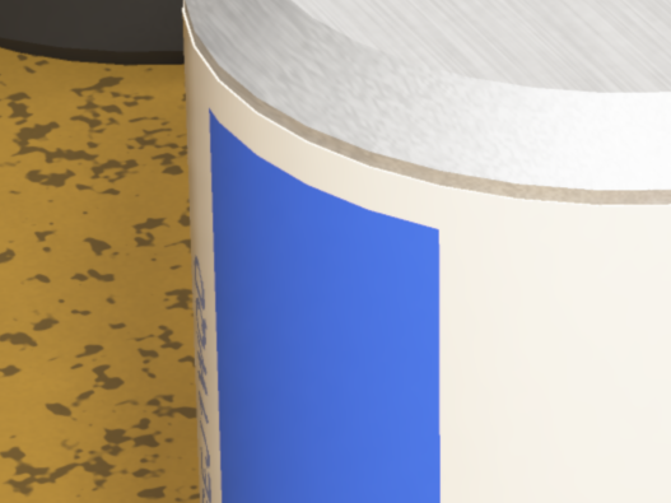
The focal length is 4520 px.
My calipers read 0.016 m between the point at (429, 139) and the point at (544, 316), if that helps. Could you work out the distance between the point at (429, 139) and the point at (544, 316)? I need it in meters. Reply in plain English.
The straight-line distance between the point at (429, 139) and the point at (544, 316) is 0.016 m.

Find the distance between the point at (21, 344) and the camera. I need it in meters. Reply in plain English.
The point at (21, 344) sits 0.643 m from the camera.

